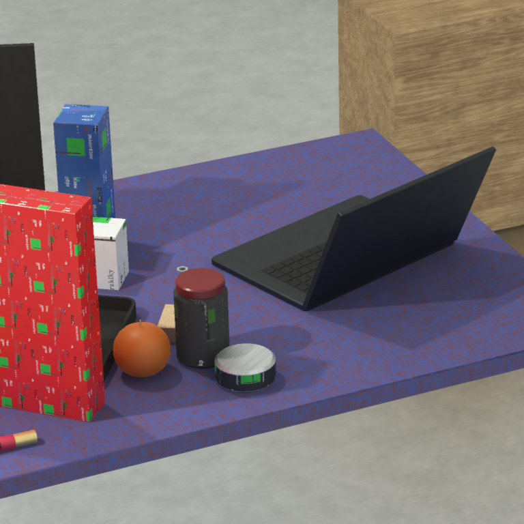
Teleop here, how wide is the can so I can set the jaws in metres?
0.08 m
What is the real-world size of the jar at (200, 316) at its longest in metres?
0.14 m
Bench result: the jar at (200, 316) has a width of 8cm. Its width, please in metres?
0.08 m
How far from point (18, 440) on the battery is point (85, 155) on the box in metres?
0.62 m
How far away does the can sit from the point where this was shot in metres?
3.4 m
